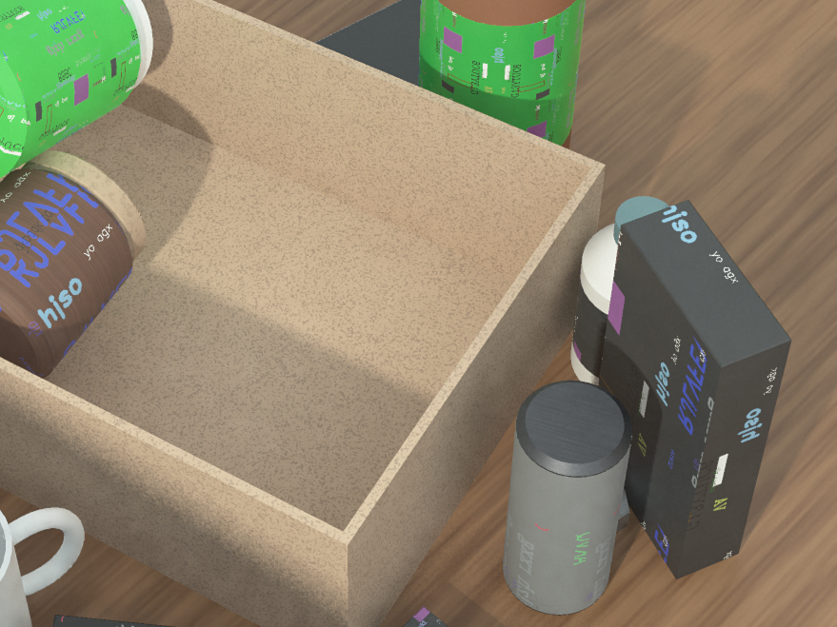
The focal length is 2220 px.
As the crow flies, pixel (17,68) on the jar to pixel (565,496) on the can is 13.5 in.
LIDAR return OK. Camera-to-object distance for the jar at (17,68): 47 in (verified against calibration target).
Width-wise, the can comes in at 2.2 in.
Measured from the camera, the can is 43.1 in away.
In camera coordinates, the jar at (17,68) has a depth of 47 in.
